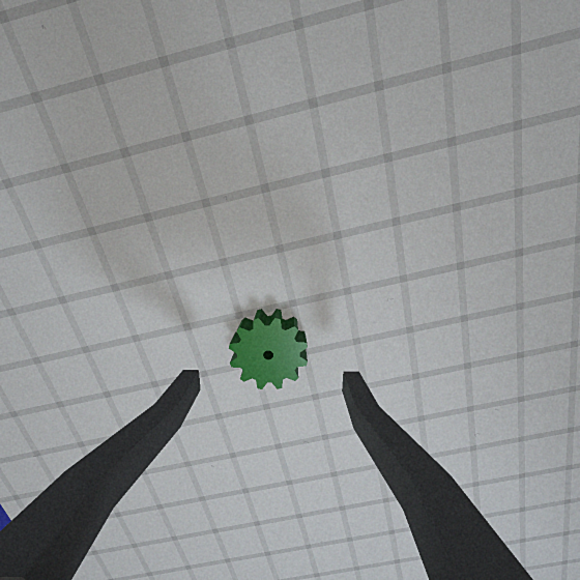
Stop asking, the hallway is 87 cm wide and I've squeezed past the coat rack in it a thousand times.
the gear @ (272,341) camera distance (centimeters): 17
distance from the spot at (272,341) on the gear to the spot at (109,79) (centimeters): 18
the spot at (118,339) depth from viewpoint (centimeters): 19
